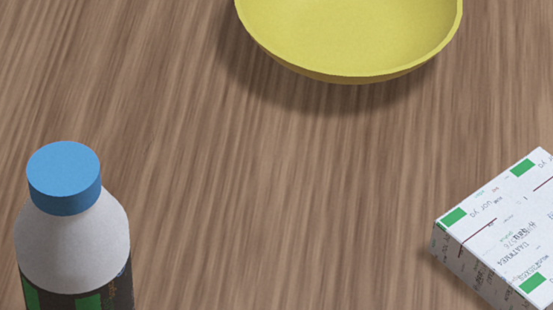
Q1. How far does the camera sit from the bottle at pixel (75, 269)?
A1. Estimated at 52.7 cm.

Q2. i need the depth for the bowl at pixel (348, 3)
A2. Looks like 78.1 cm.

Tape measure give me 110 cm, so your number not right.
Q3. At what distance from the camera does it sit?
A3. It's 110 cm away.

